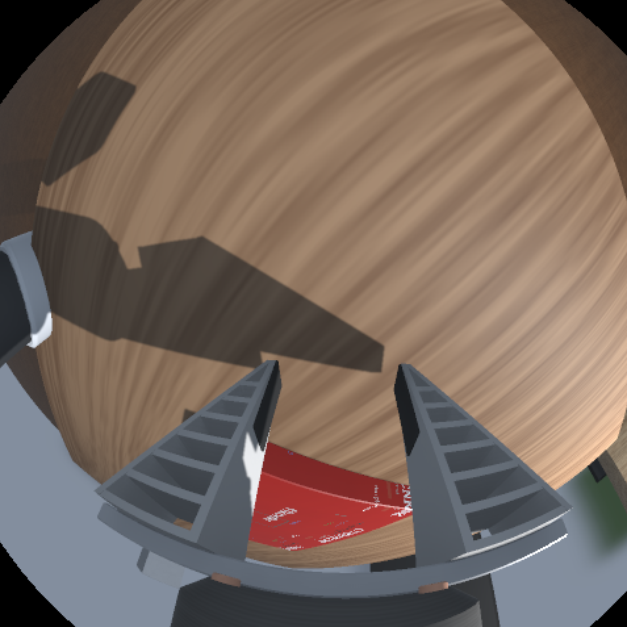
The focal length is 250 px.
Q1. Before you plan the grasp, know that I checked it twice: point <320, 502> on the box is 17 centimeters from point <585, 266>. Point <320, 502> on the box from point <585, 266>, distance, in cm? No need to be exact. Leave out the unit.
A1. 17

